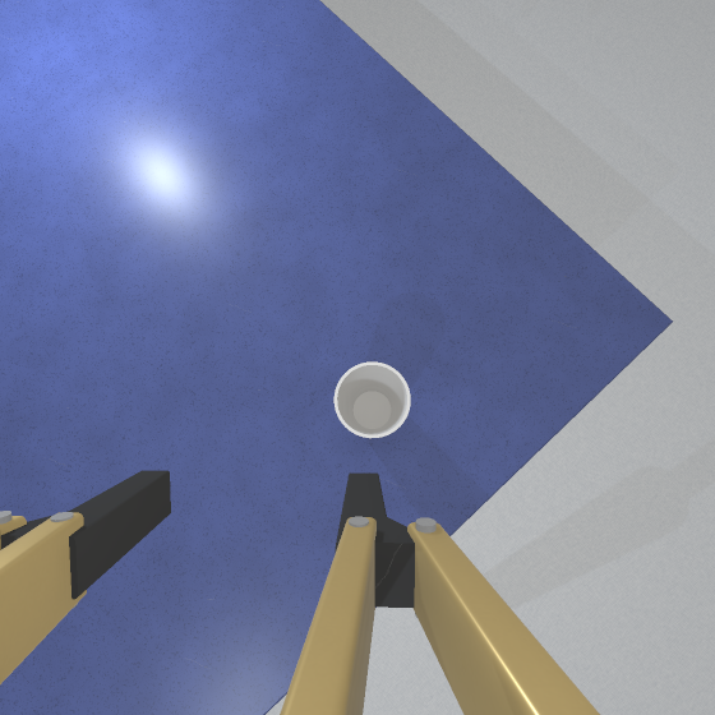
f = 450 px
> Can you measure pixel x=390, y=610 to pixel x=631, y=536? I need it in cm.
~63.9 centimeters
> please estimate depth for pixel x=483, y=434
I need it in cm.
Pixel x=483, y=434 sits about 50.7 centimeters away.
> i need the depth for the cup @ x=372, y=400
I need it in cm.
Around 51.5 centimeters.
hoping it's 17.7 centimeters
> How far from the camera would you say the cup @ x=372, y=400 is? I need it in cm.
Depth: 51.5 centimeters.
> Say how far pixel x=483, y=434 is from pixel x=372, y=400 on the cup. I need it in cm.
I get 13.1 centimeters.
